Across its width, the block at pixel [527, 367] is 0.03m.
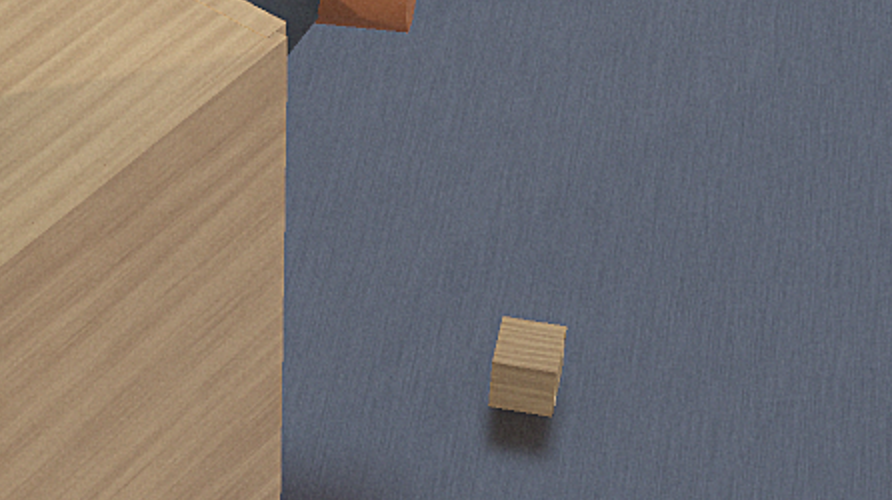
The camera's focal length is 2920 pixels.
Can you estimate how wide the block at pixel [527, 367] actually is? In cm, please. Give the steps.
Actual span ≈ 3.0 cm (given)
Answer: 3.0 cm
